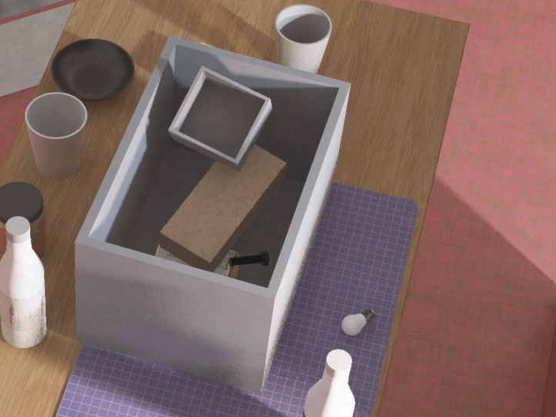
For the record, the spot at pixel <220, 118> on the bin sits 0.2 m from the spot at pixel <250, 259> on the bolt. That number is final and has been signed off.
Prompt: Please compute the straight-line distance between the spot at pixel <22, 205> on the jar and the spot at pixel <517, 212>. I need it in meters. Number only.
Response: 1.33

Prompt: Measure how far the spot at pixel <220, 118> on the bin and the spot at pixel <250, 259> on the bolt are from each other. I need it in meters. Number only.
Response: 0.2

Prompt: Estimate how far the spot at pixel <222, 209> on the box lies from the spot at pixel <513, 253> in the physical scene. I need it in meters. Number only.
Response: 1.12

